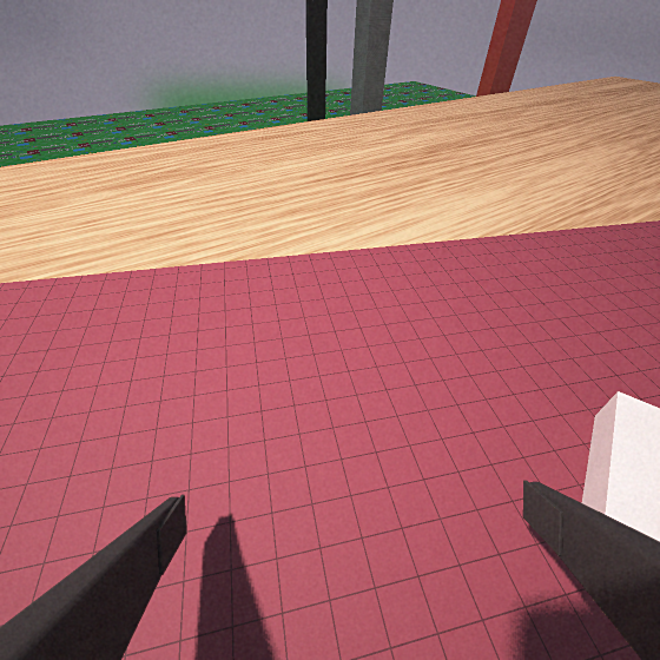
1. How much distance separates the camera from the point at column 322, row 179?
approximately 36.3 cm
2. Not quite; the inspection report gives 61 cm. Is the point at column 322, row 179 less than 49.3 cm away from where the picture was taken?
no
